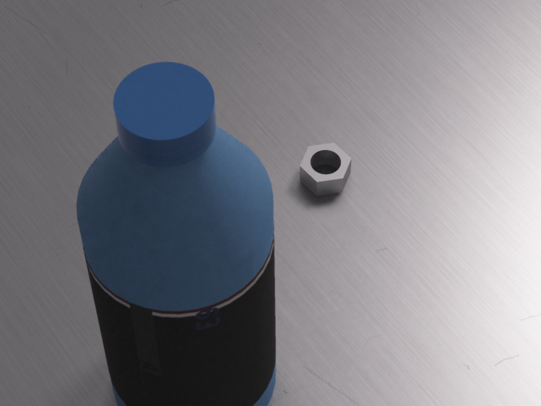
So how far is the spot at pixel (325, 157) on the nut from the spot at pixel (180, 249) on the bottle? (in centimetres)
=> Straight line: 18.3 cm.
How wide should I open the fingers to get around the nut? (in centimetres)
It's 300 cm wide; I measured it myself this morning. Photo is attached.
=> It looks closer to 2.1 cm, so I'd double-check that 300 cm.
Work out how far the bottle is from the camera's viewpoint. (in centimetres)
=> Roughly 44.3 cm.
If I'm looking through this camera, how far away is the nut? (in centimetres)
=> Somewhere near 61.5 cm.
